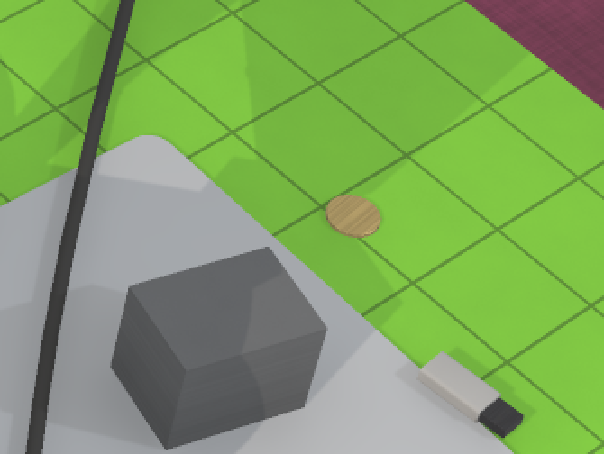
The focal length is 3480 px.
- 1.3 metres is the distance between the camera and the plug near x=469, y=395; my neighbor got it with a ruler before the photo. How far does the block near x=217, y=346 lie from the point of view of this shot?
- Around 1.24 metres.
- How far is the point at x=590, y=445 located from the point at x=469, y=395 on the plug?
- Around 0.05 metres.
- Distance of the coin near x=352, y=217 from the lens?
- Around 1.37 metres.
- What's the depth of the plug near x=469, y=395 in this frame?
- 1.3 metres.
